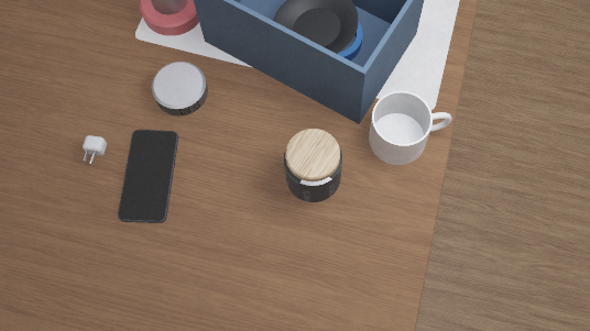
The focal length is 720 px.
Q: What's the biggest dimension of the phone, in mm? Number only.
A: 145
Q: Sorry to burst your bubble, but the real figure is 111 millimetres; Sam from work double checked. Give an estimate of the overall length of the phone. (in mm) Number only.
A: 111
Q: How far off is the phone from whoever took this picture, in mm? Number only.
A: 840
